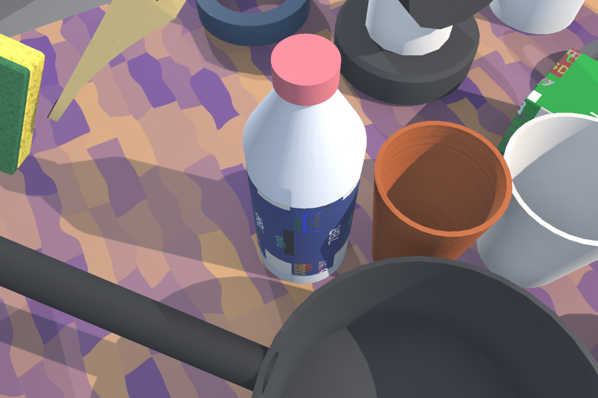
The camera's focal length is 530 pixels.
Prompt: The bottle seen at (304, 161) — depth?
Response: ~25.1 centimeters

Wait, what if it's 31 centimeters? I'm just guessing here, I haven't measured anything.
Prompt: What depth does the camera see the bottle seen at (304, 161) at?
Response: ~25.1 centimeters

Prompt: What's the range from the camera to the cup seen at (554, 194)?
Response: ~37.2 centimeters

